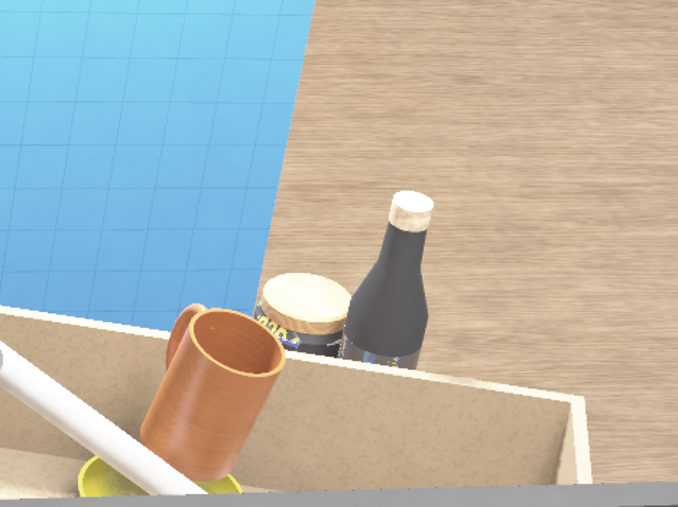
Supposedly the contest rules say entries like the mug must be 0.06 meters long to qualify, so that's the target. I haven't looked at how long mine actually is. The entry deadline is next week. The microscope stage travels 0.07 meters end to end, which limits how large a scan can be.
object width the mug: 0.07 meters.
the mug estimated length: 0.12 meters.
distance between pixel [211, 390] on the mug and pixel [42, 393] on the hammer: 0.13 meters.
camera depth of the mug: 2.37 meters.
